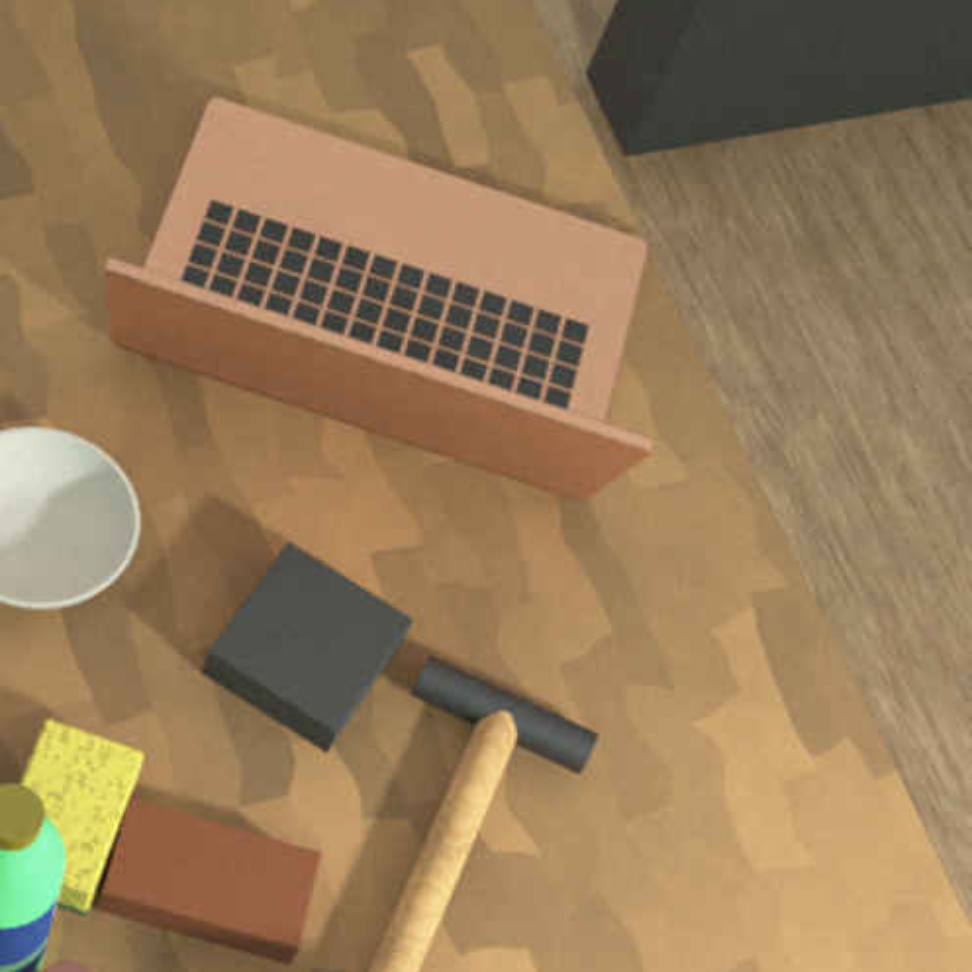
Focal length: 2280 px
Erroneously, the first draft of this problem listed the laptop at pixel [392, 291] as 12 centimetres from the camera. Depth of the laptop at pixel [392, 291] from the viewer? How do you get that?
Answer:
Actual size ≈ 31.7 cm
Endpoints: (159, 219), (619, 372)
Size in the image = √((619 − 159)² + (372 − 219)²) = 485 px
Distance = focal length × actual size / size in the image = 2280 × 31.7 / 485 = 149.0 cm
